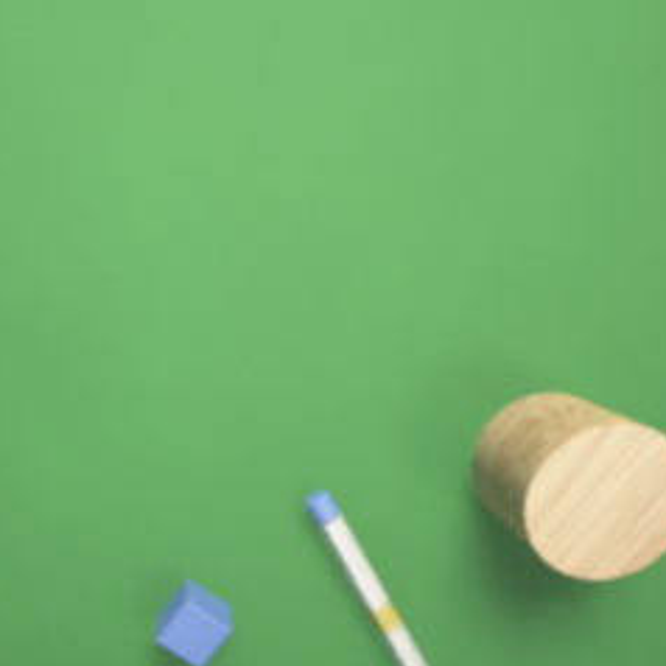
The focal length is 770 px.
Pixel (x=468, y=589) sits 12 in from the camera.
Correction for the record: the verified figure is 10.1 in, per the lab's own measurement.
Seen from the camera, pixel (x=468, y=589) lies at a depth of 10.1 in.
